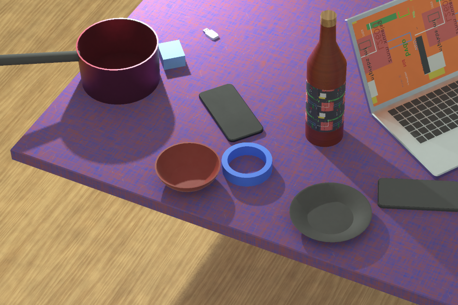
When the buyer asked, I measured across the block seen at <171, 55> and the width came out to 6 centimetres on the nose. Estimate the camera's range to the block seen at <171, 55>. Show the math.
True size ≈ 6.0 cm (as stated)
Edges: (159, 57), (183, 52)
Size in the image = √((183 − 159)² + (57 − 52)²) = 25 px
Focal length ≈ 1320 px
Depth = focal length × true size / size in the image = 1320 × 6.0 / 25 = 316.8 cm
